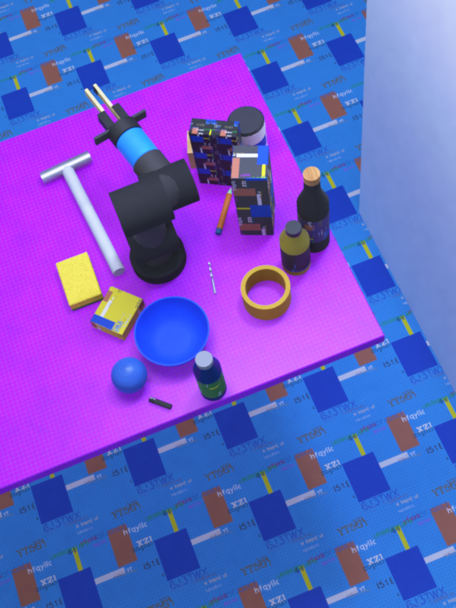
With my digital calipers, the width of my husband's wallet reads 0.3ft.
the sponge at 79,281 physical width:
0.2ft.
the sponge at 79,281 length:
0.3ft.
